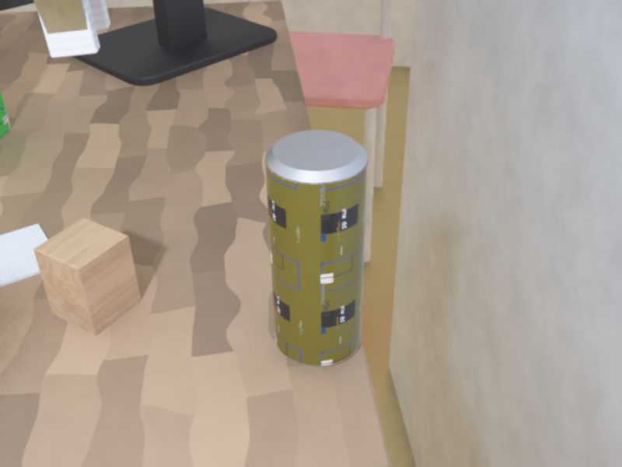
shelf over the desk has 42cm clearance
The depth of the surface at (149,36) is 87cm.
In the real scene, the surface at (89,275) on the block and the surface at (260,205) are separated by 18cm, point to point.
